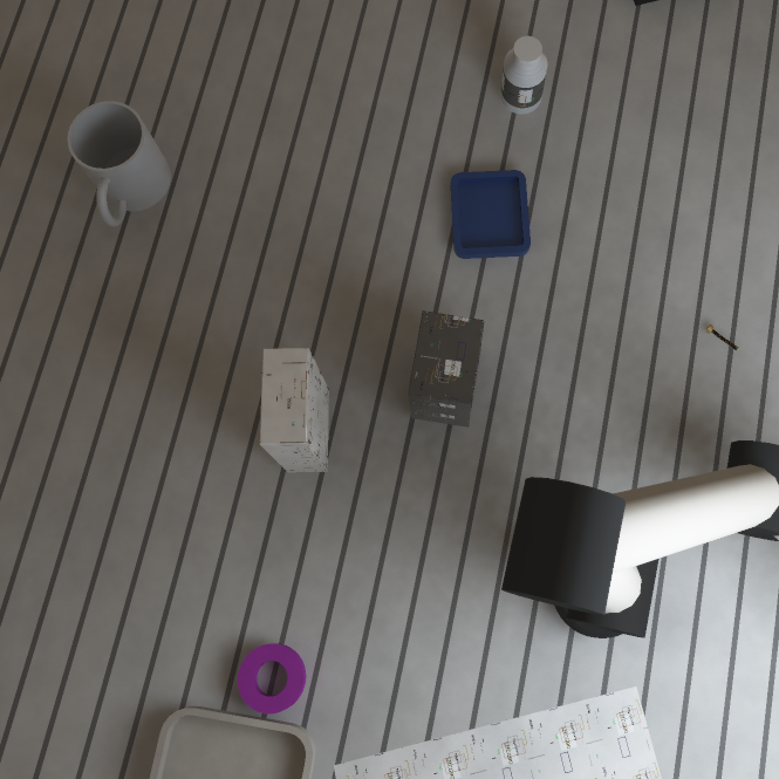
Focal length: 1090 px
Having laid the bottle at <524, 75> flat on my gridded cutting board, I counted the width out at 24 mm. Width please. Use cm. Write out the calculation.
Actual span = 2.4 cm (from the question)
No estimate is needed, so the answer is 2.4 cm.
